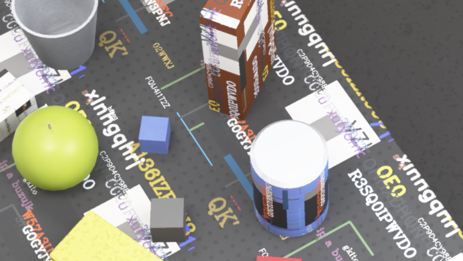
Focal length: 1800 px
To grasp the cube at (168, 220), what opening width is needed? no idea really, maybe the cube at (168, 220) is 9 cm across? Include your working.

Distance ≈ 174.4 cm
Edges: (150, 220), (185, 220)
Size in pixels = 185 − 150 = 35 px
Real size = distance × size in pixels / focal length = 174.4 × 35 / 1800 = 3.4 cm
